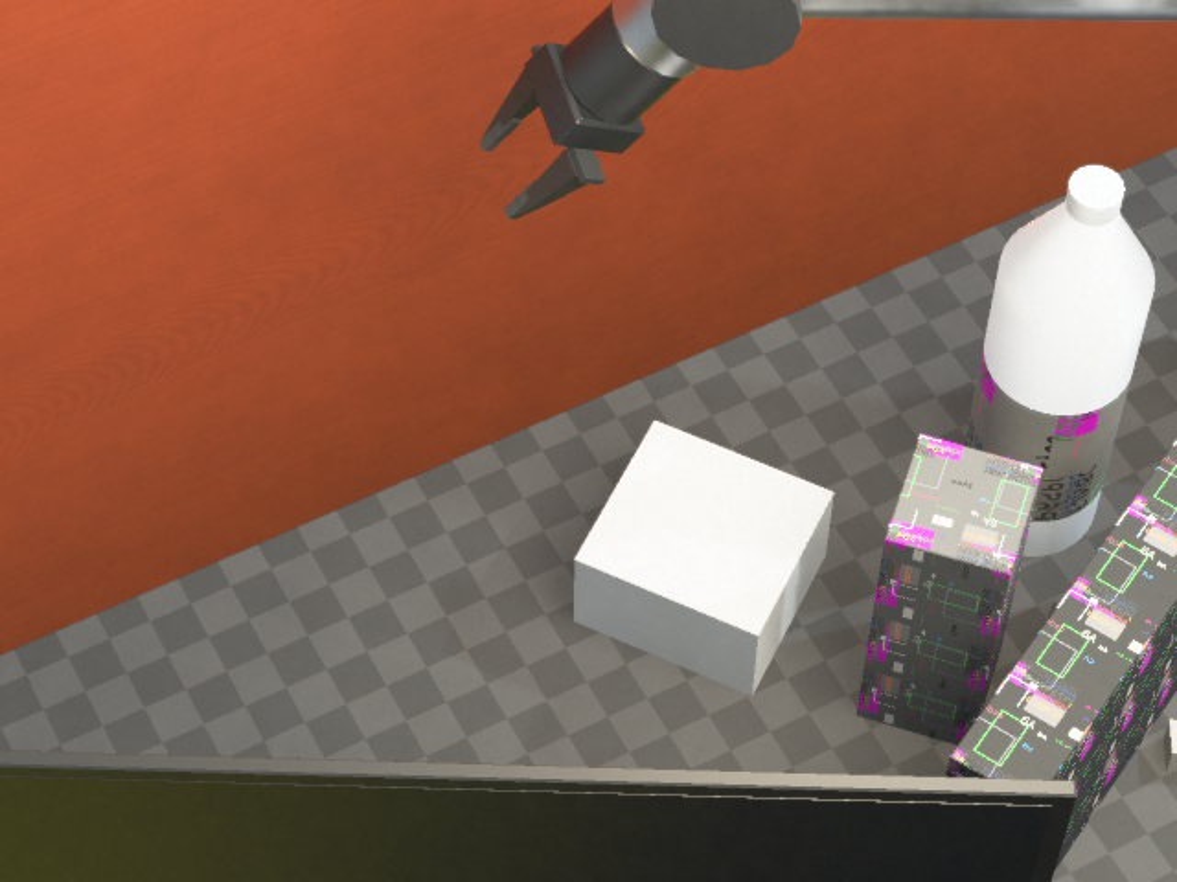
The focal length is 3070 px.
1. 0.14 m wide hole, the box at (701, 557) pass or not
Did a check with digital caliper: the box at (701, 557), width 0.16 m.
nope
